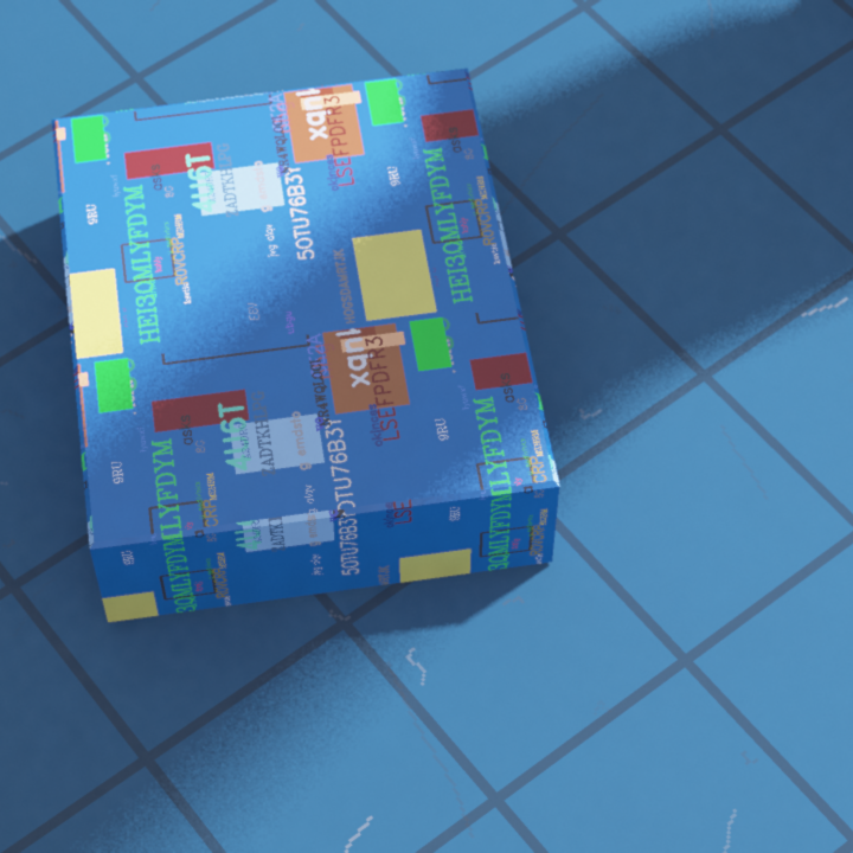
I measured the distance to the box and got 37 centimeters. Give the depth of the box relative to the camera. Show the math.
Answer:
Depth = 37.0 cm, as given
Answer: 37.0 cm
